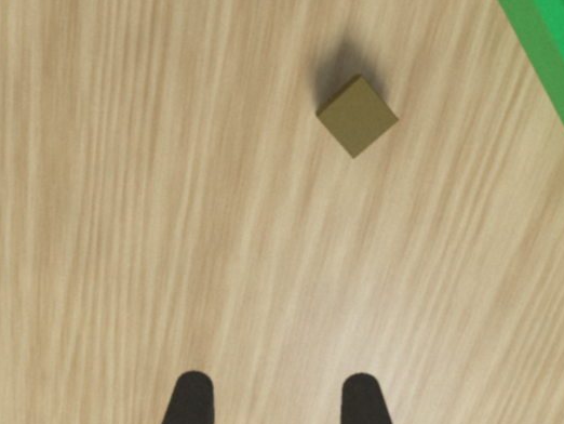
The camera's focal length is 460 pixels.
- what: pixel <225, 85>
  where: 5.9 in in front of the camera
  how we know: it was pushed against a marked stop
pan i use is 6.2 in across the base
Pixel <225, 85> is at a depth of 5.9 in.
